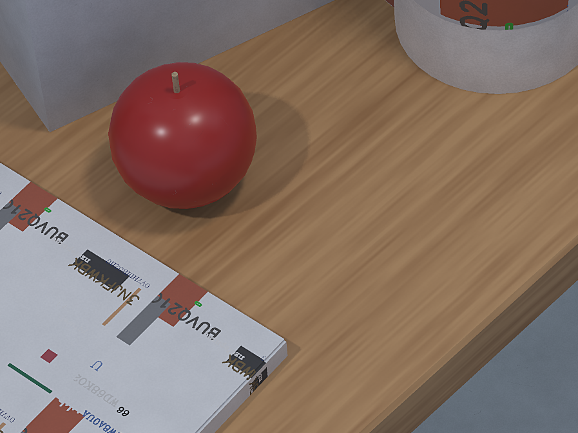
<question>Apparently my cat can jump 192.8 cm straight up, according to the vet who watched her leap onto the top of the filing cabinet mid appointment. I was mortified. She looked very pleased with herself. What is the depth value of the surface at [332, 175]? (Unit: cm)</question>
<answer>112.6 cm</answer>
